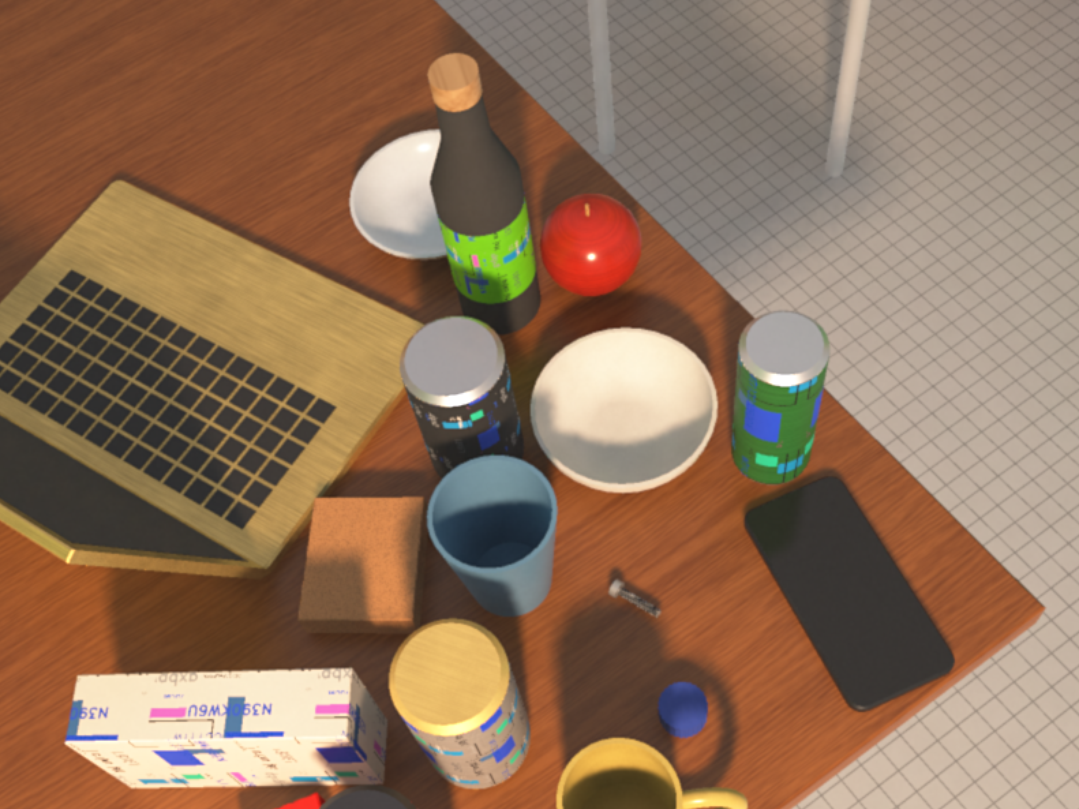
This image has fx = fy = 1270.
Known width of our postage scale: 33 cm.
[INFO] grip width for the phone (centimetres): 7
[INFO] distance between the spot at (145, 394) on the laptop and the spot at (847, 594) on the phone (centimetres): 52
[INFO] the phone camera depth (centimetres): 80
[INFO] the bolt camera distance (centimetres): 82
